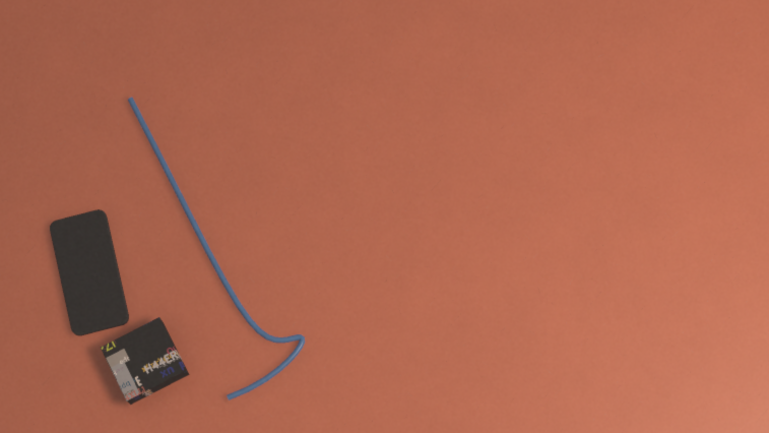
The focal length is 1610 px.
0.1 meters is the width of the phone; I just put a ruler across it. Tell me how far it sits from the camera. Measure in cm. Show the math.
True size ≈ 10.0 cm (your figure)
Edge pixels: (60, 279), (117, 266)
Size in pixels = √((117 − 60)² + (279 − 266)²) = 58 px
Distance = focal length × true size ÷ size in pixels = 1610 × 10.0 ÷ 58 = 277.6 cm
